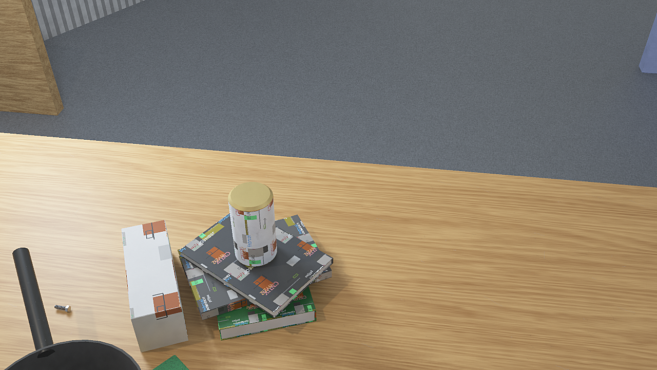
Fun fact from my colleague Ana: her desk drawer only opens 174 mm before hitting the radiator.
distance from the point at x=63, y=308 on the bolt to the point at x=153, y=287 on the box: 171 mm
